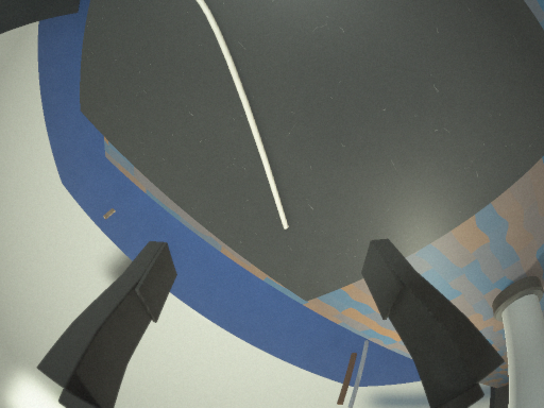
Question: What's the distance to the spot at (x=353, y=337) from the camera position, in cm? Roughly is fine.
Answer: I'd estimate 210 centimeters.

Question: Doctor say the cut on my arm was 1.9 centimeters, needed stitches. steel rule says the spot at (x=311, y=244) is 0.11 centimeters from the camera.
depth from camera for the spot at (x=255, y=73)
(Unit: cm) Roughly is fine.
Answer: That's 16 centimeters.

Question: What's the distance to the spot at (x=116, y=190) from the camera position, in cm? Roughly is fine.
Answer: 227 centimeters from the camera.

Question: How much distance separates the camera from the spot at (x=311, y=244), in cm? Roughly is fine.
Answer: Roughly 25 centimeters. The 0.11 centimeters figure must have the wrong number or unit.

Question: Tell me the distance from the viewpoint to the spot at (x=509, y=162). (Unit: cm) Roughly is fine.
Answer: 10 centimeters, roughly.

